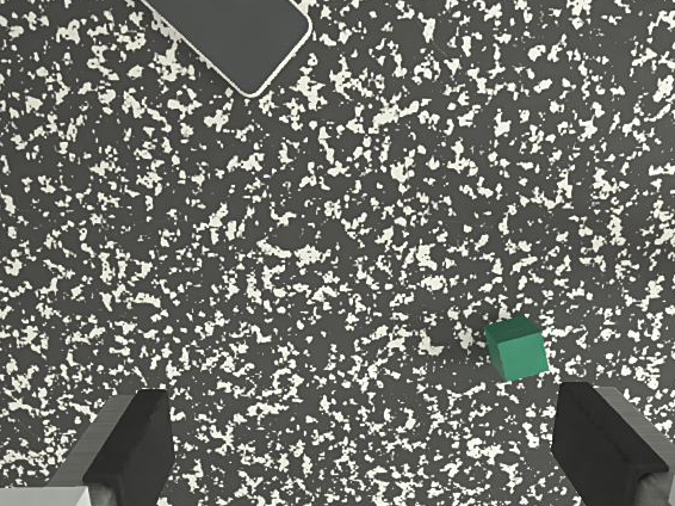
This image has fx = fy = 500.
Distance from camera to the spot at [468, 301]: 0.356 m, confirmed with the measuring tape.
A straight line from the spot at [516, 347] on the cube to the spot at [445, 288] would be 0.061 m long.
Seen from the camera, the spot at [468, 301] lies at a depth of 0.356 m.
